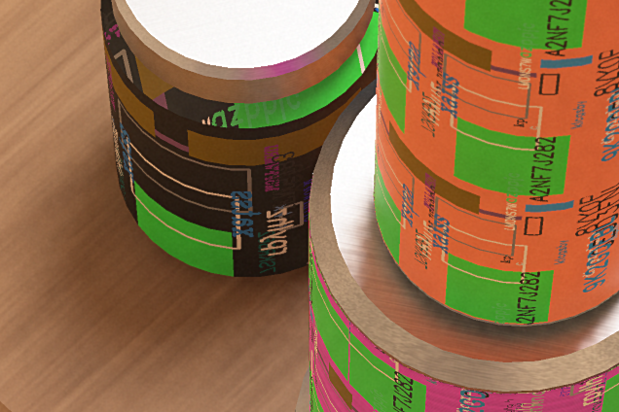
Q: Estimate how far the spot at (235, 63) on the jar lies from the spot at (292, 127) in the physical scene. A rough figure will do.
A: 1 in
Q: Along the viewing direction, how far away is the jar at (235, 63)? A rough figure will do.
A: 34 in
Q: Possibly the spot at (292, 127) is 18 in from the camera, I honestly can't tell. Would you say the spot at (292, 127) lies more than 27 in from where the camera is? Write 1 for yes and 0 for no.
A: 1
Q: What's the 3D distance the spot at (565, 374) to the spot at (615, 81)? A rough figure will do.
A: 4 in
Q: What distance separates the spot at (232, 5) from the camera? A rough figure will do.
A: 35 in
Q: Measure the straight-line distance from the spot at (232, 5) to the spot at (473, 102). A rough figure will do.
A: 9 in
